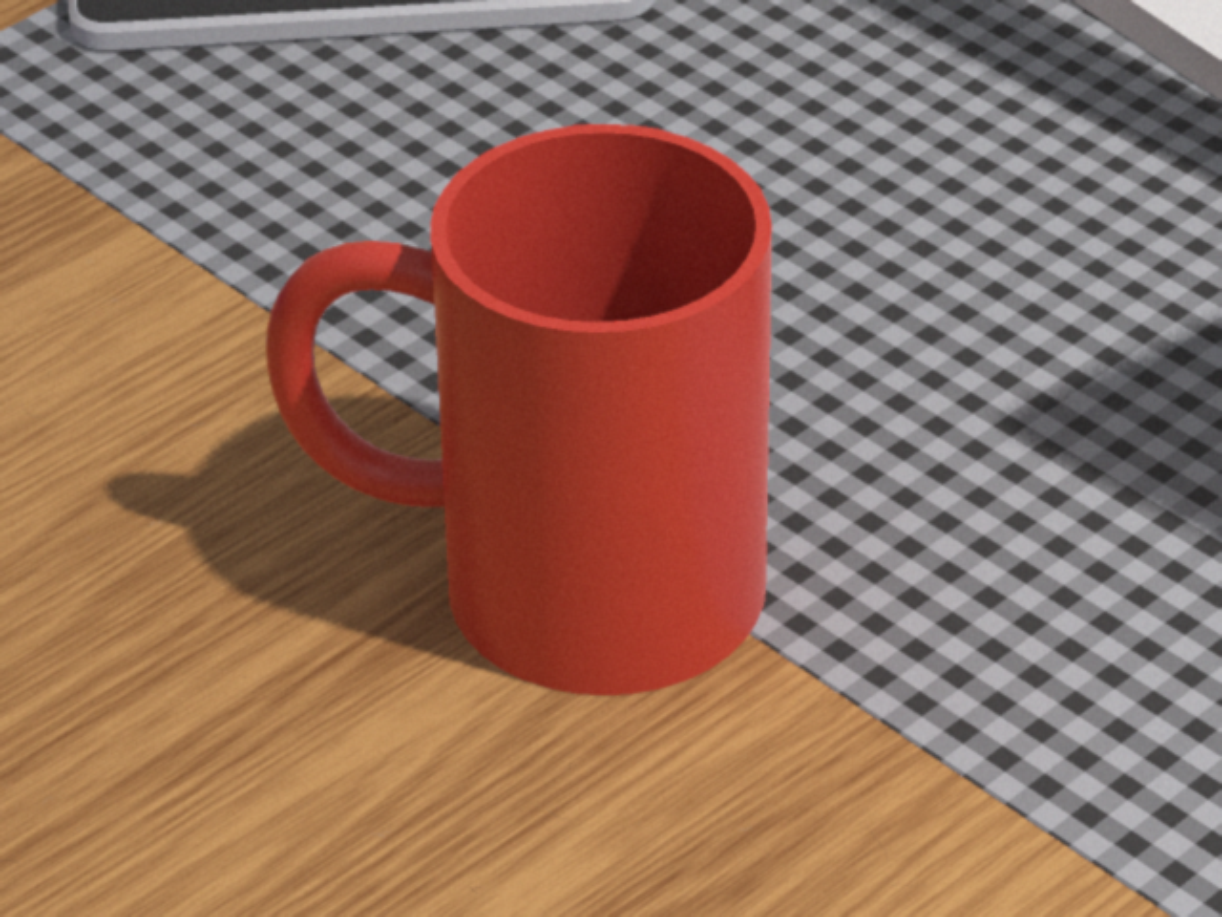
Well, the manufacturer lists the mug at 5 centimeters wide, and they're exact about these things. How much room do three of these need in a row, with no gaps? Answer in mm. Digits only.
150

